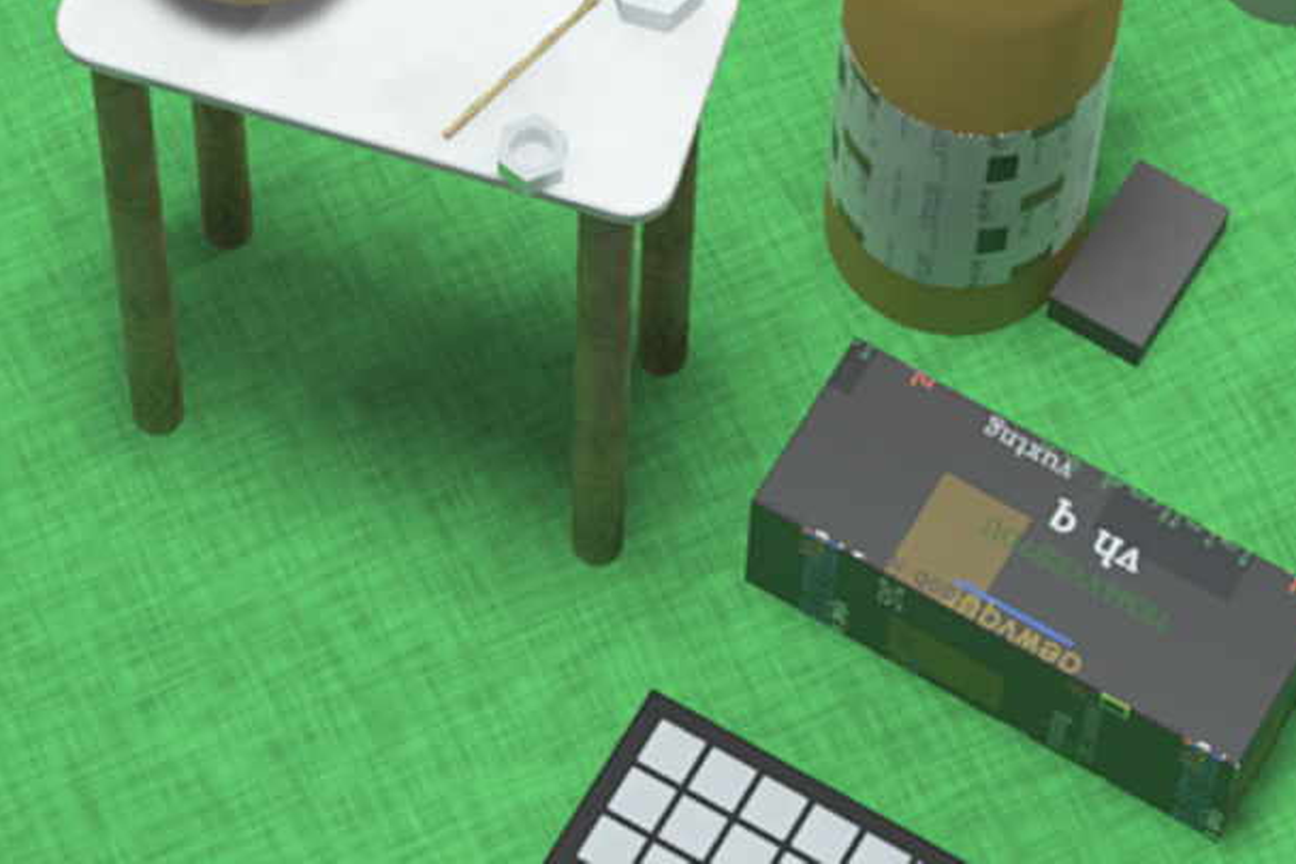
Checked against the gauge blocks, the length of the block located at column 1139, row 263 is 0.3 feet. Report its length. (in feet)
0.3 feet.

